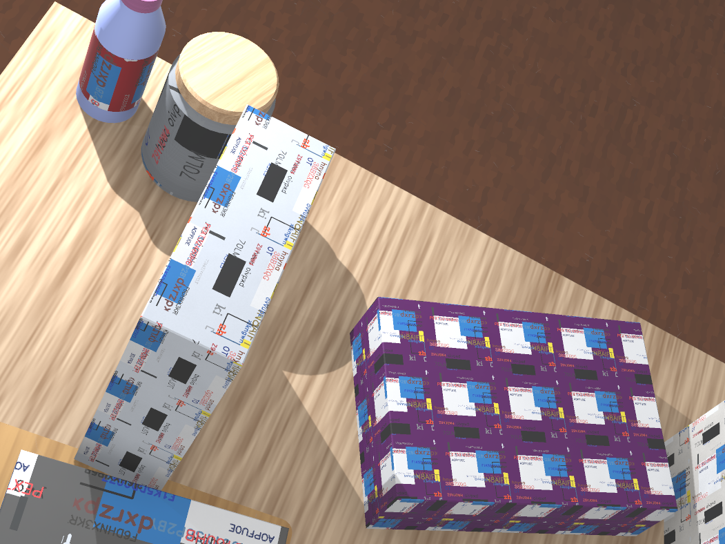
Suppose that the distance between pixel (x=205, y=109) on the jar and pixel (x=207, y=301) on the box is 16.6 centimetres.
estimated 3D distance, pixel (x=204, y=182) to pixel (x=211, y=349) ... 21.1 centimetres
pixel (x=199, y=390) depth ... 54.4 centimetres
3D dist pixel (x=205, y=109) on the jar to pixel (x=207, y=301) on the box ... 16.6 centimetres
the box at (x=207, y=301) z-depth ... 52.5 centimetres
